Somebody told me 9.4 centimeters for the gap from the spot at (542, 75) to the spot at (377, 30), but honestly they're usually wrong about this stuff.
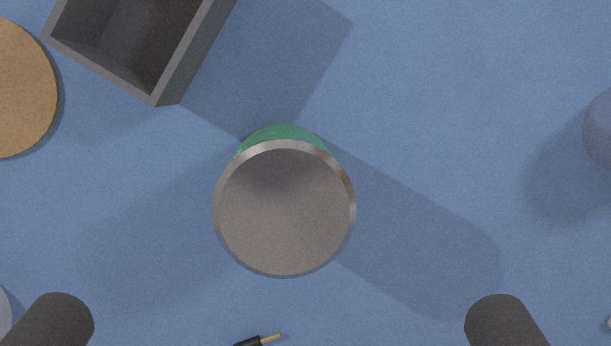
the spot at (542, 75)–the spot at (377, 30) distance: 13.1 centimeters
